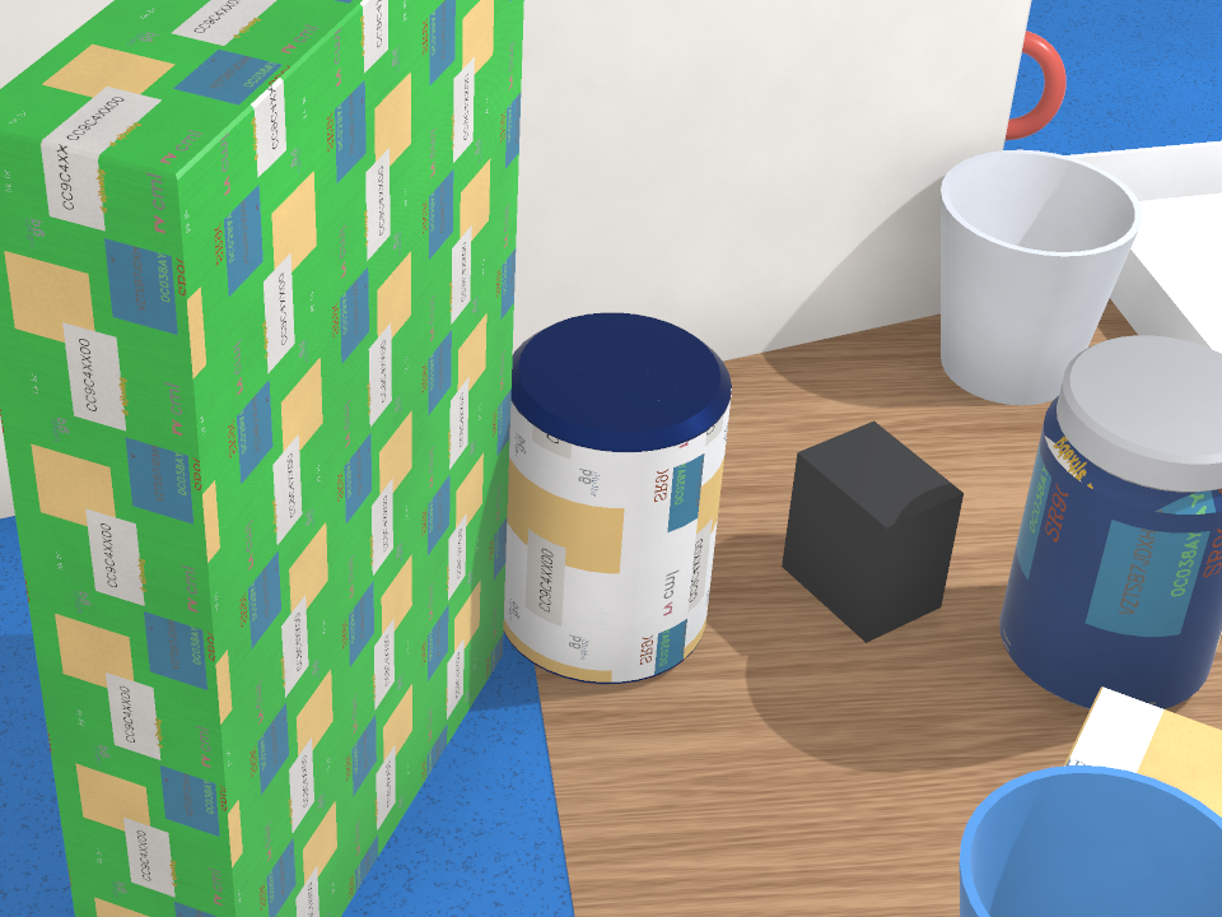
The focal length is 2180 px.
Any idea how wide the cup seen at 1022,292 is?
2.7 inches
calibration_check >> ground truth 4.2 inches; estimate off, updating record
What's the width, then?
4.2 inches
